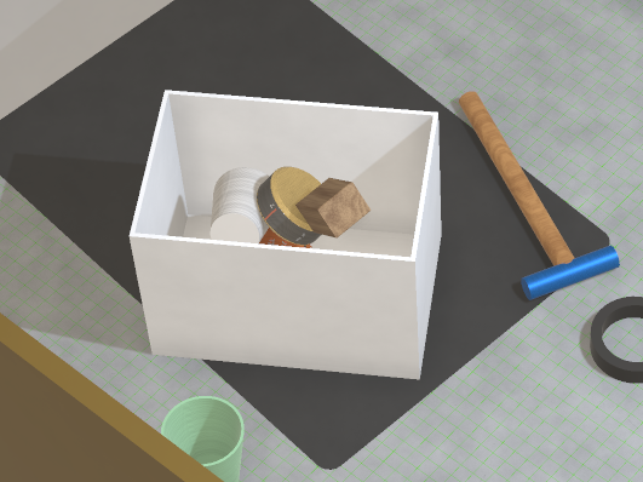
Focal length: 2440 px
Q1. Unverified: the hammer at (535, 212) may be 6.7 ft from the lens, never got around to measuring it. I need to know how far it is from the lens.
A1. 9.1 ft.

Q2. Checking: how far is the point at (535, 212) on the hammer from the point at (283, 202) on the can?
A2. 1.1 ft.

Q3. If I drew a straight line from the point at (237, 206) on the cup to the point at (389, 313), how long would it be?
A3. 0.7 ft.

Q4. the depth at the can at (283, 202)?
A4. 8.6 ft.

